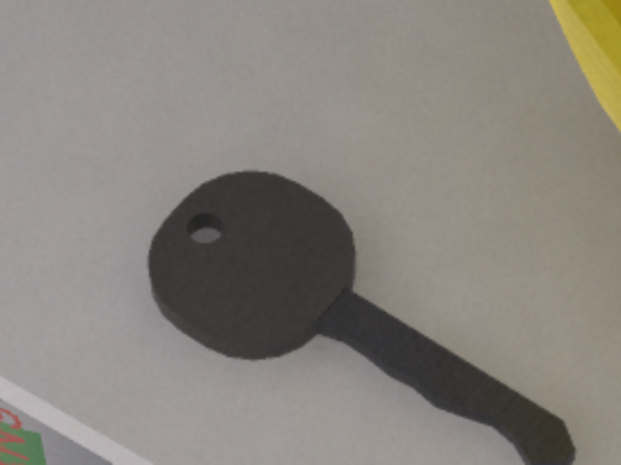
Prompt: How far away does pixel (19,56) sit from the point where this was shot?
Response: 37.8 cm

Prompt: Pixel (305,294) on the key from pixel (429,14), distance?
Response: 4.2 cm

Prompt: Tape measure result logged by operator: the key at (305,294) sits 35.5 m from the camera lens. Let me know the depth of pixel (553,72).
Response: 37.4 cm

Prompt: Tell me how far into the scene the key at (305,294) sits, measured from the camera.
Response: Roughly 35.5 cm. The 35.5 m figure must have the wrong number or unit.

